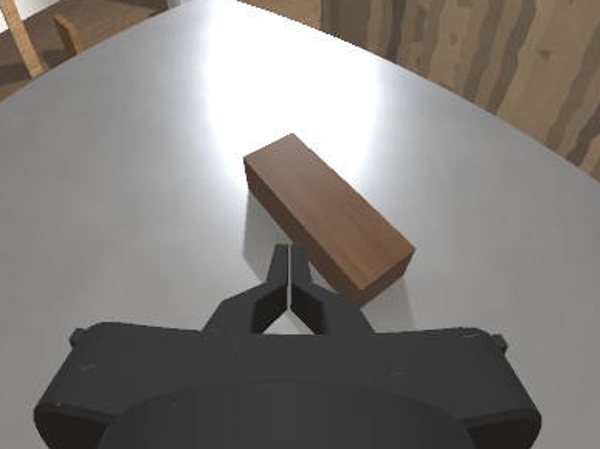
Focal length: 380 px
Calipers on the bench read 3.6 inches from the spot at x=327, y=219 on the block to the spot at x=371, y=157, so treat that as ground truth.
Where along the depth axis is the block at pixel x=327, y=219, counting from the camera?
8 inches

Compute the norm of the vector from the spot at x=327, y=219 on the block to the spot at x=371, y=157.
3.6 inches

